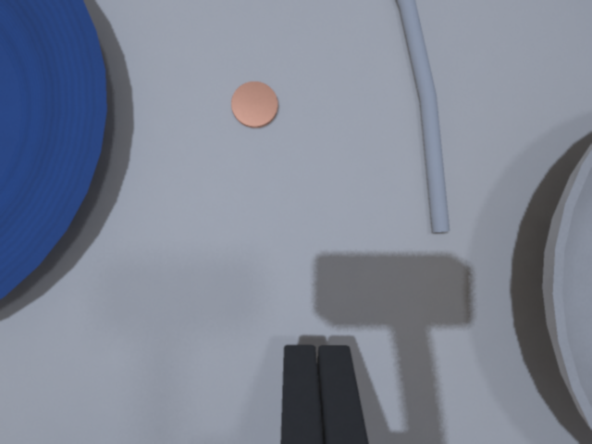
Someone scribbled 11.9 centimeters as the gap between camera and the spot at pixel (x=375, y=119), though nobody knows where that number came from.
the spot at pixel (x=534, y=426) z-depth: 13.7 centimeters.
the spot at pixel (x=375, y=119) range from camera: 14.3 centimeters.
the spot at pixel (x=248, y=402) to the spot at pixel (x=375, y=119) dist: 12.8 centimeters.
